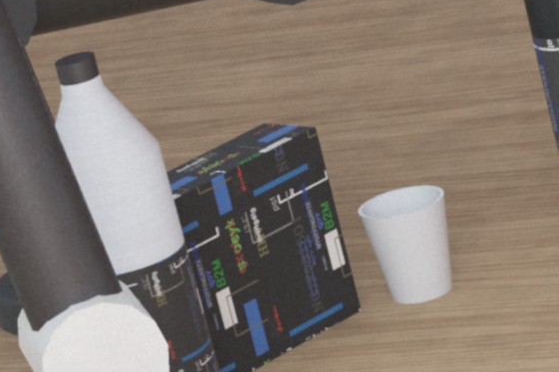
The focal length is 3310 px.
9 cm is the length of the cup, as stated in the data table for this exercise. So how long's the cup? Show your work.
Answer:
Physical size ≈ 9.0 cm (from the question)
So the length is 9.0 cm.
